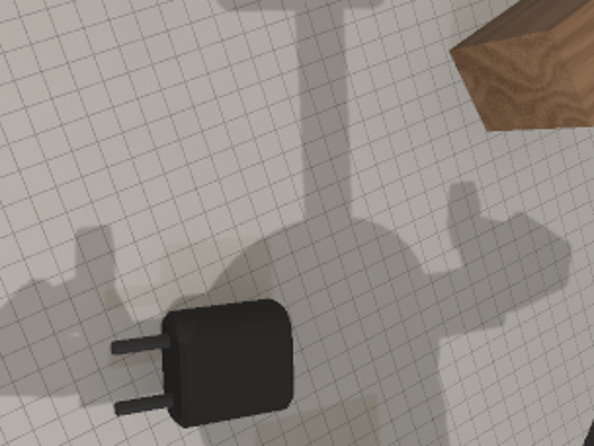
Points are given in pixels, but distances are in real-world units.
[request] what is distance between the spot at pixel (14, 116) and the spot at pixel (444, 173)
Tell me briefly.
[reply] roughly 0.158 meters
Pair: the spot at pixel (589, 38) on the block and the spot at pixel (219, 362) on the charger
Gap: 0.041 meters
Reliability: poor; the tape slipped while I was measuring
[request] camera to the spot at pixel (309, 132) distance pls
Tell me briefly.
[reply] Estimated at 0.266 meters.
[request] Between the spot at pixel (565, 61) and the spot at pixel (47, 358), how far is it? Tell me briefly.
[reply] Straight line: 0.187 meters.
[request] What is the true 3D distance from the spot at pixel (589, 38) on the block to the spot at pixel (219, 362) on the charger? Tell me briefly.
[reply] Around 0.157 meters.
